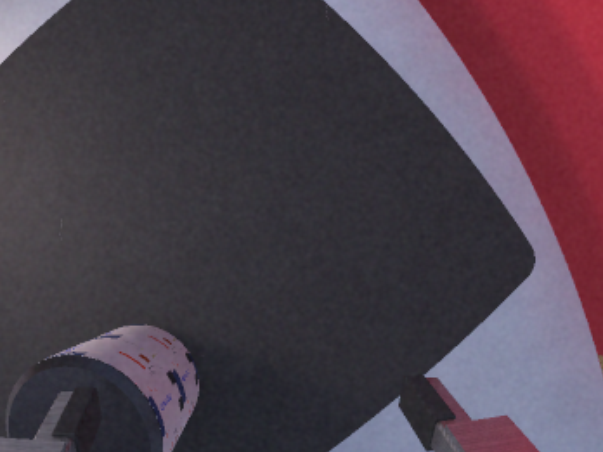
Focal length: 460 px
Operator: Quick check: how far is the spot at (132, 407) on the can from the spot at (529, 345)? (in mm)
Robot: About 259 millimetres
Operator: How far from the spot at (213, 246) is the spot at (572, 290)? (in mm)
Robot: About 253 millimetres
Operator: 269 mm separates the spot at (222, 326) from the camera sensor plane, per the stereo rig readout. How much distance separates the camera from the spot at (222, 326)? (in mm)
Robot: 269 millimetres
